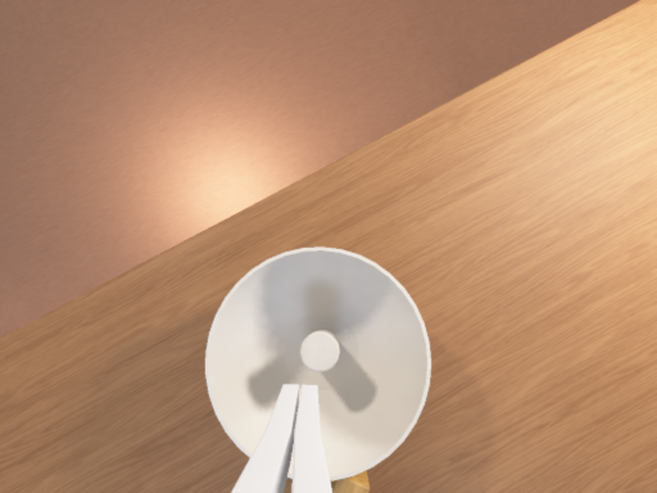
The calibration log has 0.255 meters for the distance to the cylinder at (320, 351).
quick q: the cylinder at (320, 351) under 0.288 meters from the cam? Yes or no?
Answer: Yes.
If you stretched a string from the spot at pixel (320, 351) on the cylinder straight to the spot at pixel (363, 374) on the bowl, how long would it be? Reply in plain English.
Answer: 0.053 meters
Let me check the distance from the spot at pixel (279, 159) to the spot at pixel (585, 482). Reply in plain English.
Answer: 0.735 meters
